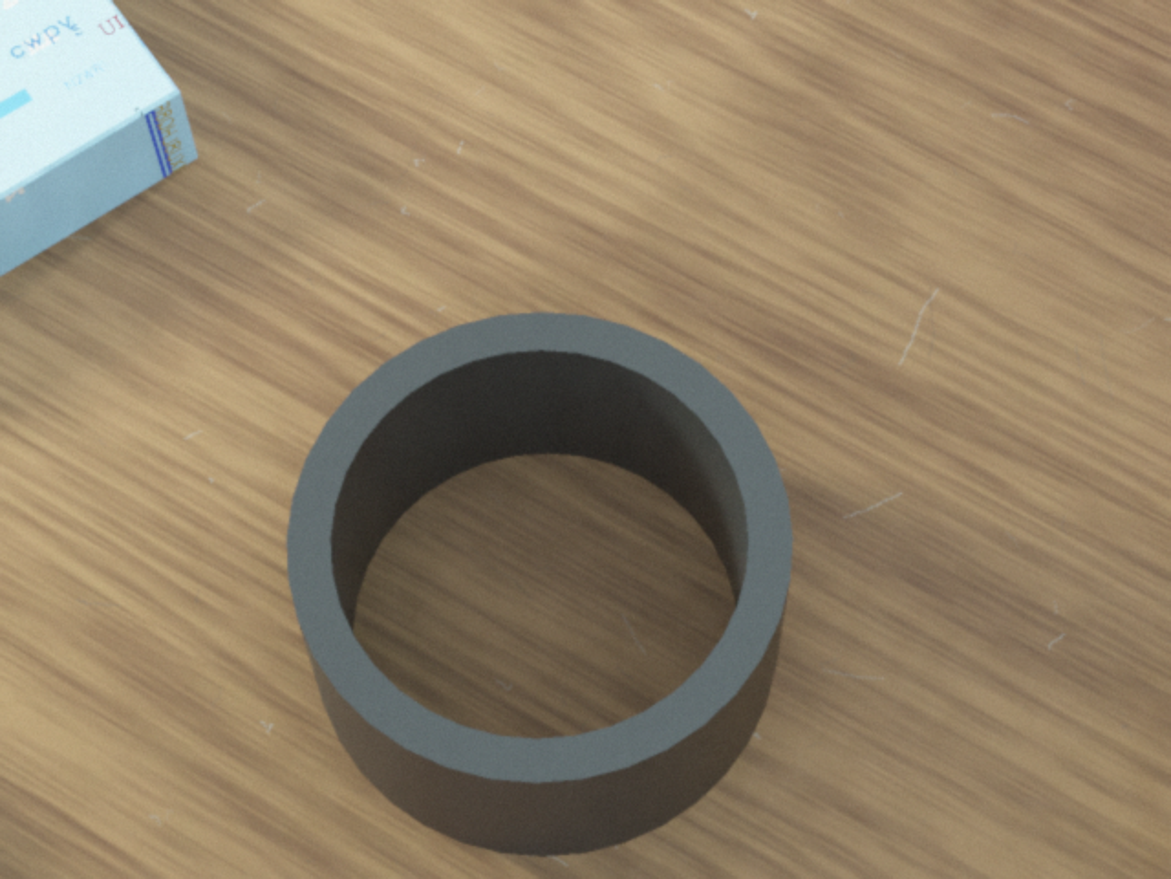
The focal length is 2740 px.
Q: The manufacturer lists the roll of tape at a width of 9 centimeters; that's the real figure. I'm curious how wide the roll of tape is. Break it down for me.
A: True span ~ 9.0 cm (your figure)
So the width is 9.0 cm.
